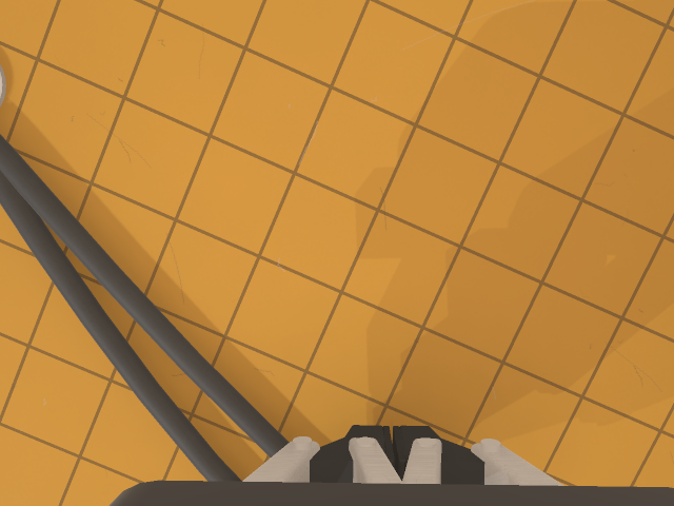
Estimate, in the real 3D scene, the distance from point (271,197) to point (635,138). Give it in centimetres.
9.7 centimeters

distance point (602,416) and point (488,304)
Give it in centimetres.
4.6 centimeters

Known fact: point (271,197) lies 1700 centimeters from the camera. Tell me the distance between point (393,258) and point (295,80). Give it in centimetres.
5.3 centimeters

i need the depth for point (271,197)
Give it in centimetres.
I think there's been a mix-up: it looks like 15 centimeters, not 1700 centimeters.

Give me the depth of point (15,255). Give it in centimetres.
15.3 centimeters

